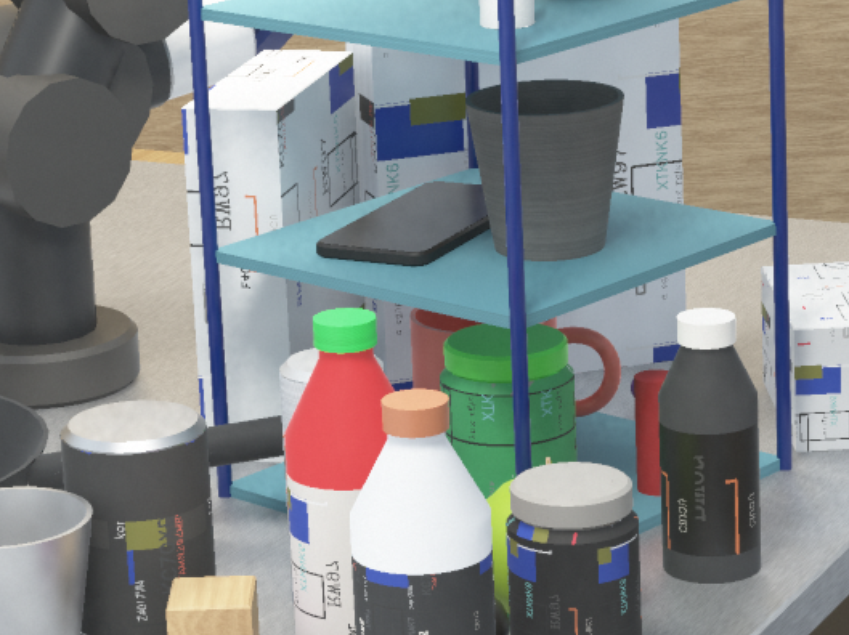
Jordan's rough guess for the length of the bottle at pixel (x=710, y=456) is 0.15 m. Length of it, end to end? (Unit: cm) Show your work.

Depth ≈ 168.5 cm
Edge pixels: (706, 308), (712, 582)
Apparent size = √((712 − 706)² + (582 − 308)²) = 274 px
Focal length ≈ 3270 px
True size = depth × apparent size / focal length = 168.5 × 274 / 3270 = 14.1 cm
